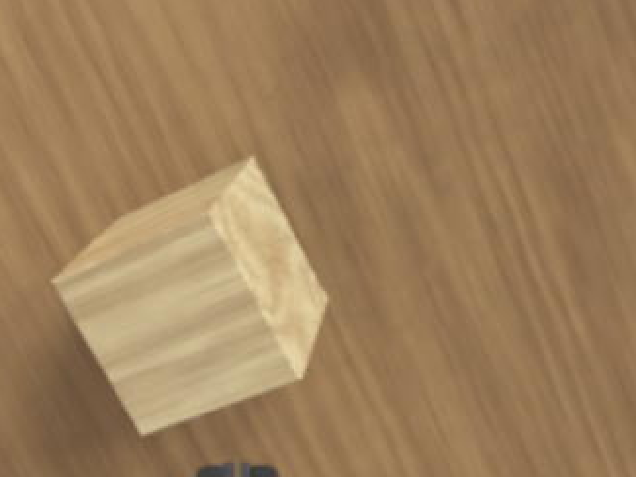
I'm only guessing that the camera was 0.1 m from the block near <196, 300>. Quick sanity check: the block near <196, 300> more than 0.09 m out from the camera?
Yes.
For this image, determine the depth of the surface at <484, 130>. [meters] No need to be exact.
0.13 m or so.
